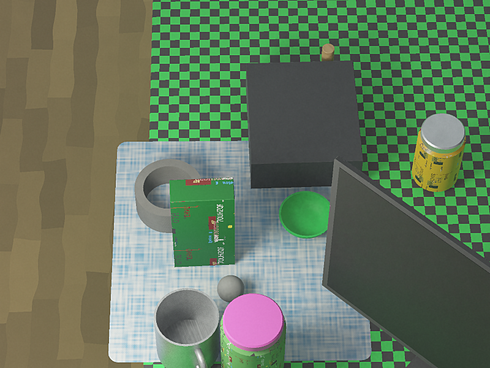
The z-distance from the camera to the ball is 2.12 metres.
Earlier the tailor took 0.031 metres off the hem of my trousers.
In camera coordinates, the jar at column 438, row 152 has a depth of 2.17 metres.
